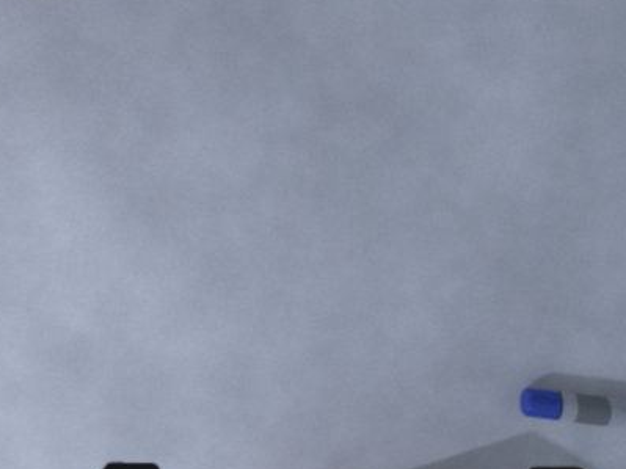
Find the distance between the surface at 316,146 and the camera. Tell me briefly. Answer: Around 22.3 cm.
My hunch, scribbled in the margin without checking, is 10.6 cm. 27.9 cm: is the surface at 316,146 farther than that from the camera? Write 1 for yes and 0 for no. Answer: 0
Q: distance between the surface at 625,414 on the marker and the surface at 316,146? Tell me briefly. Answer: Straight line: 16.4 cm.
